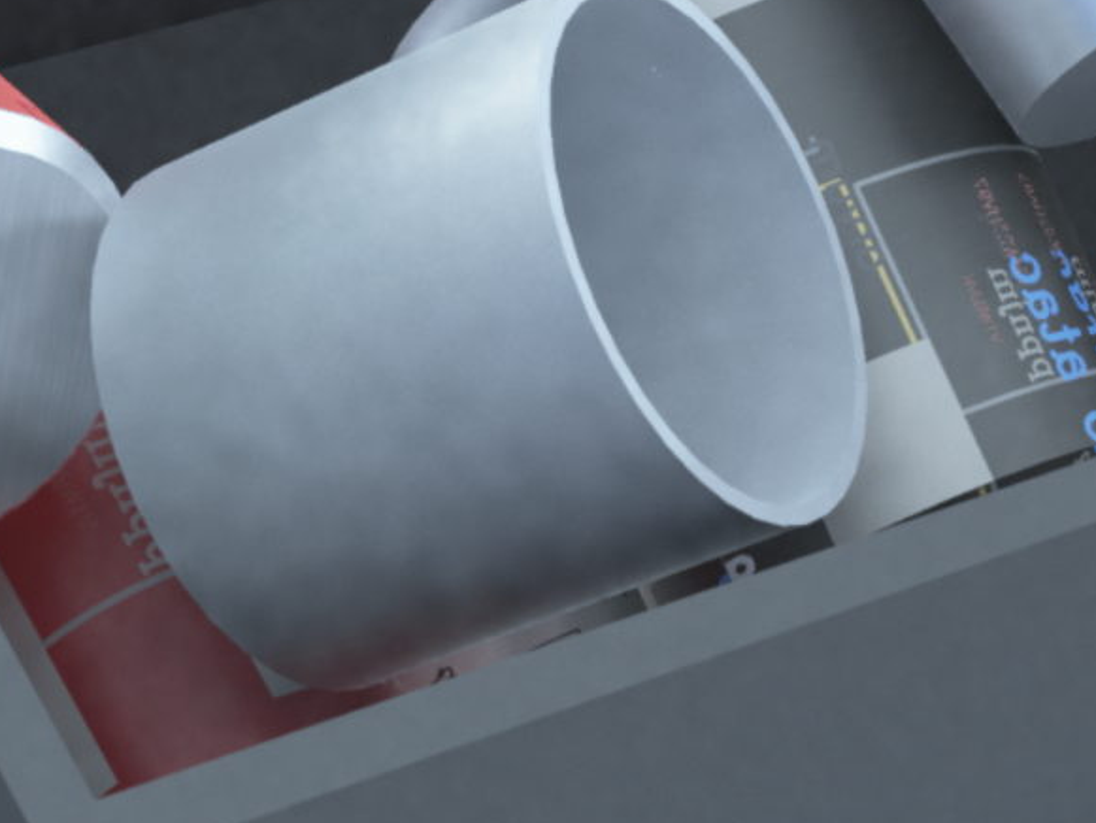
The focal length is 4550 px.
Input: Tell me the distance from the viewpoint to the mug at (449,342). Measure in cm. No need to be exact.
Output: I'd say 62 cm.
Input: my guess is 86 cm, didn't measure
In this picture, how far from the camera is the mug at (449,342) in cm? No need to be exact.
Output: 62 cm or so.
